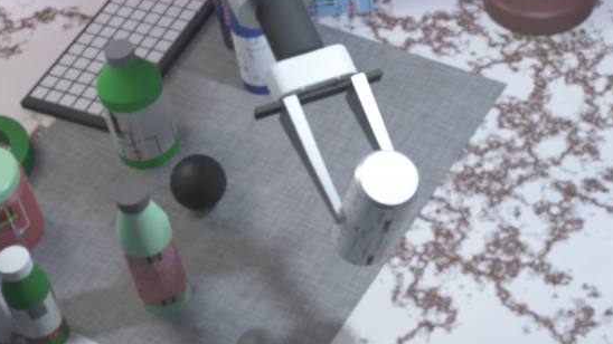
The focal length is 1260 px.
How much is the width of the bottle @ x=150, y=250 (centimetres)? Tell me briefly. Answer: Something like 4.6 centimetres.
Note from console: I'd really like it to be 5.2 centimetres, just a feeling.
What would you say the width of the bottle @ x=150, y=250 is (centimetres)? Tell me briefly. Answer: Close to 4.6 centimetres.
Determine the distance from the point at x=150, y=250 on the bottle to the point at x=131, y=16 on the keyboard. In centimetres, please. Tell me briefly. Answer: About 44.3 centimetres apart.
